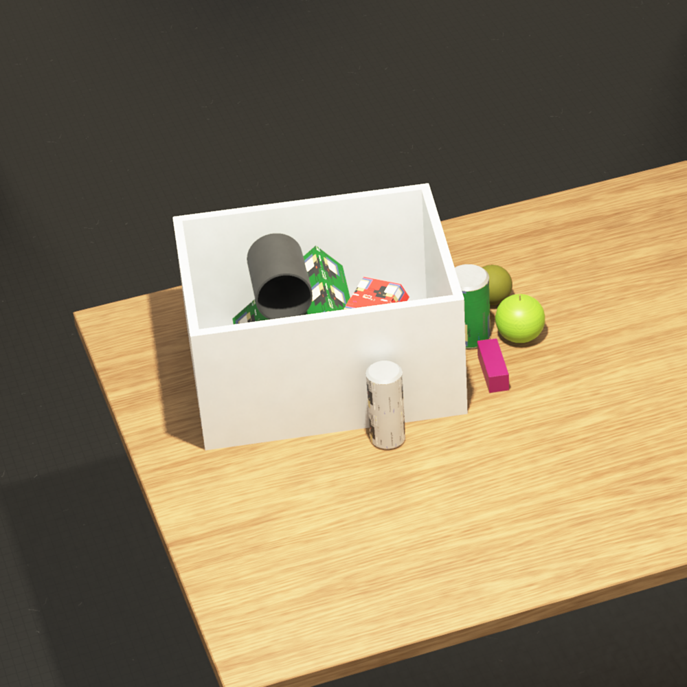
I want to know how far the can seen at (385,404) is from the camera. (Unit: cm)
332 centimeters
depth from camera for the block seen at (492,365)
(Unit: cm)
347 centimeters
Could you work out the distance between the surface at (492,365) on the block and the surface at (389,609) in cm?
51 centimeters
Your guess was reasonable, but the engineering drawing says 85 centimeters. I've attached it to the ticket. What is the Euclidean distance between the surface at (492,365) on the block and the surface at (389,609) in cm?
85 centimeters
